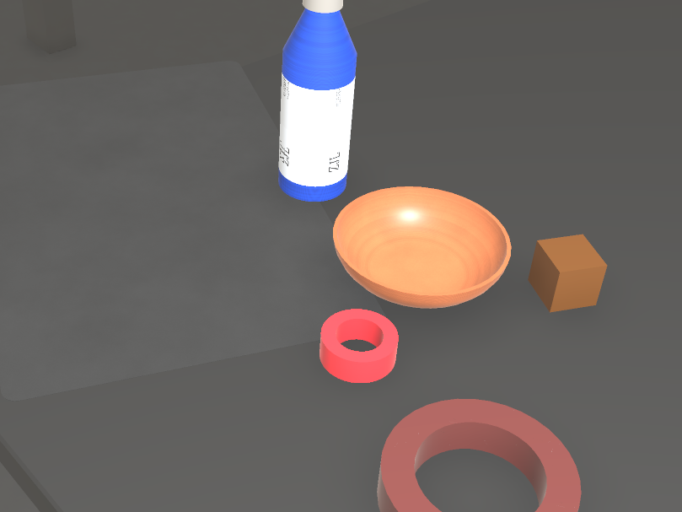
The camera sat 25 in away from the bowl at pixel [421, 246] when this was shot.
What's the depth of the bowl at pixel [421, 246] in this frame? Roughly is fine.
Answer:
25 in.
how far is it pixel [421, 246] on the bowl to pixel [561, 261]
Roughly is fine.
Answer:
Approx. 4 in.
